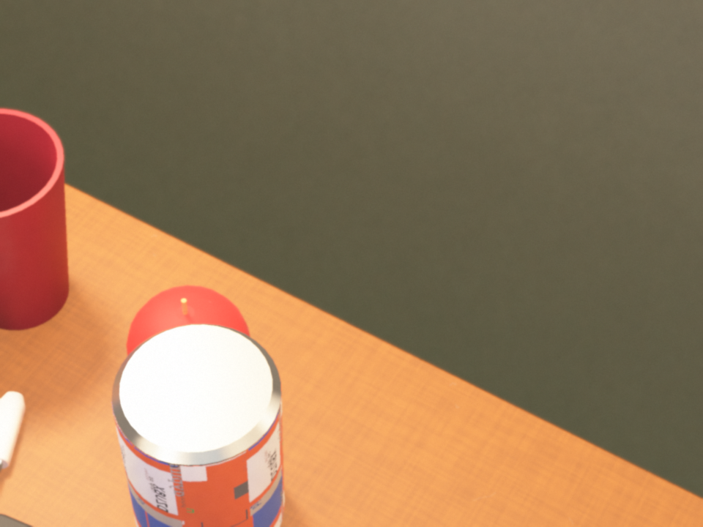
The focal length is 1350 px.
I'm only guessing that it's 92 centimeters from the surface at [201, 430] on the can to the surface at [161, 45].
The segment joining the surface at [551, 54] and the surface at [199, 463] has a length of 53.7 centimeters.
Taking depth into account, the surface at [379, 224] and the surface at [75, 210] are 49.7 centimeters apart.
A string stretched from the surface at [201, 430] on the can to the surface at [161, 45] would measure 73 centimeters.
